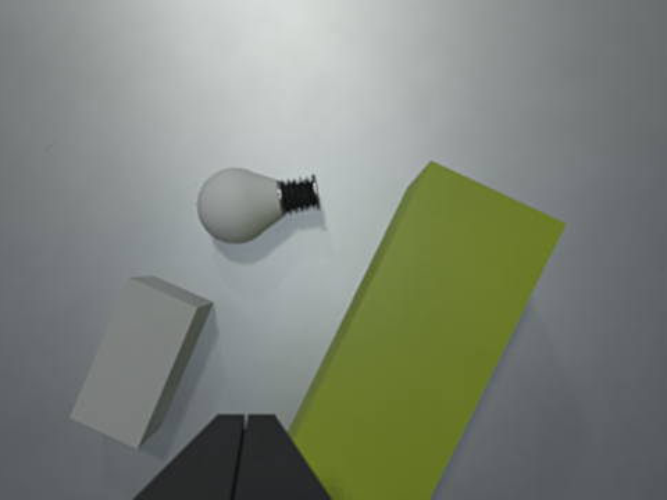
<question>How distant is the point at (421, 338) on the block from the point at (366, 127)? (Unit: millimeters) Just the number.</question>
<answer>119</answer>
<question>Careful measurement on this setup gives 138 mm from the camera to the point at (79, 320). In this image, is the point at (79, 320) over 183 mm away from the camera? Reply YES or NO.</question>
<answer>NO</answer>
